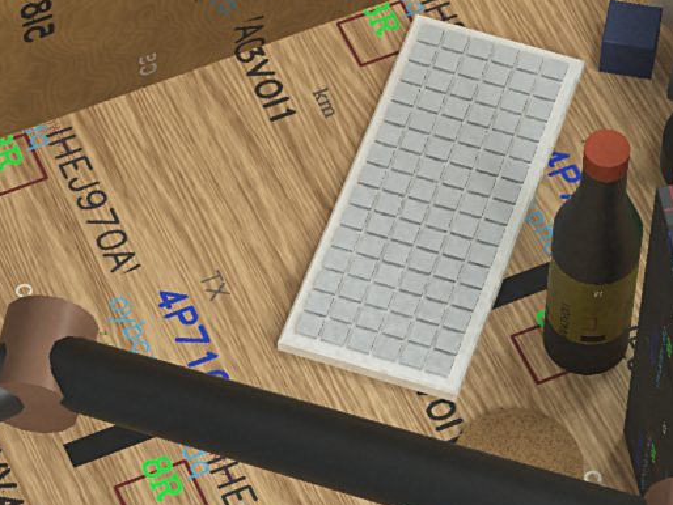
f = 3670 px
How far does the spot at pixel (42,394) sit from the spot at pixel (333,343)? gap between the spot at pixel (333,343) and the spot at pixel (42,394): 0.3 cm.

That 0.3 cm doesn't fit this picture. I'd estimate 0.3 m.

